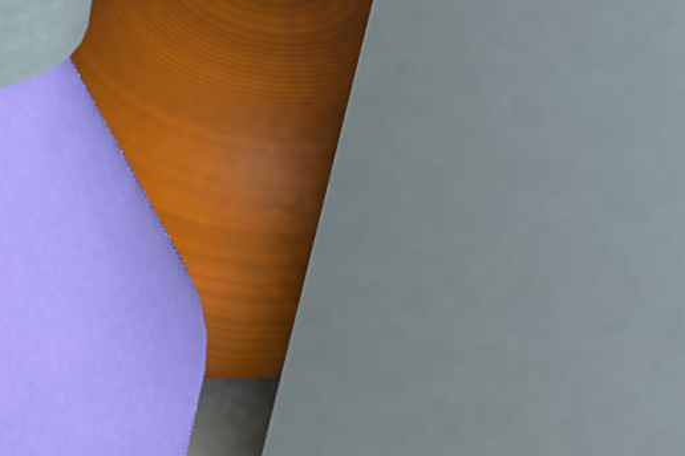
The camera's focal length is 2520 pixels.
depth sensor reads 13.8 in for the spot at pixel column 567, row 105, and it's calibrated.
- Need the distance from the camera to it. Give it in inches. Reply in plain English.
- The depth is 13.8 in.
